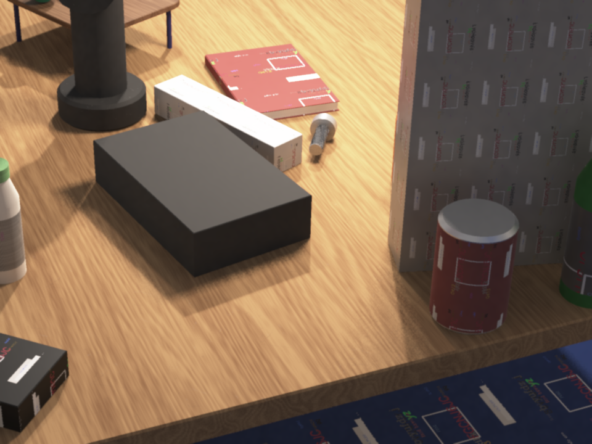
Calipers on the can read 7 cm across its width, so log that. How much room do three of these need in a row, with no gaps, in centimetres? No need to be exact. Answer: That comes to 21 cm.
